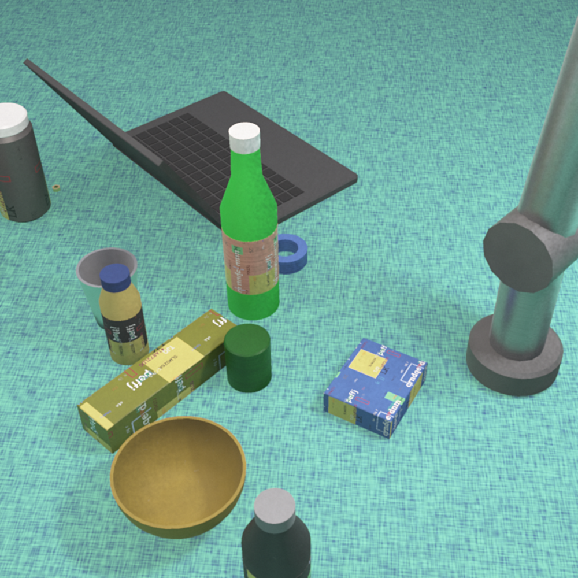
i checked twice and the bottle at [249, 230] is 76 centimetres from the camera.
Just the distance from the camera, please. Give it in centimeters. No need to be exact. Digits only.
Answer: 76
